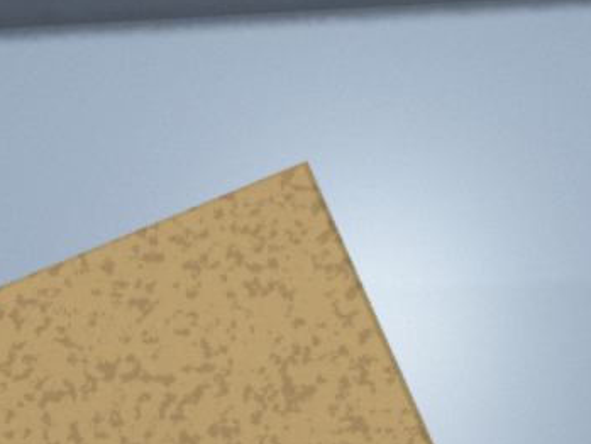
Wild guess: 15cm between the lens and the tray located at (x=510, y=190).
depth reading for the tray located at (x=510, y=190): 19.7cm.
